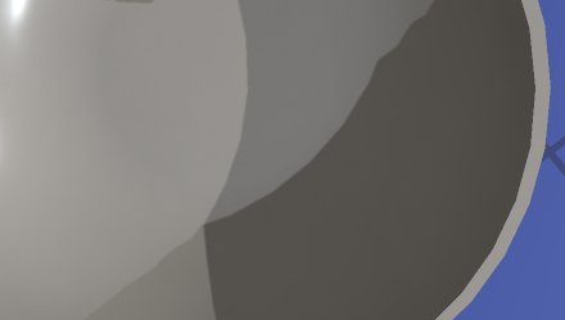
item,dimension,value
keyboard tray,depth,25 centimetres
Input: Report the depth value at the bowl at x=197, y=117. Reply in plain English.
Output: The bowl at x=197, y=117 sits about 22 centimetres away.
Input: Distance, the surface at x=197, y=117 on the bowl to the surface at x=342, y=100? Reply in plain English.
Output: The distance is about 4 centimetres.
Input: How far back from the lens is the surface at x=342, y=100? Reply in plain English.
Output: Somewhere near 21 centimetres.
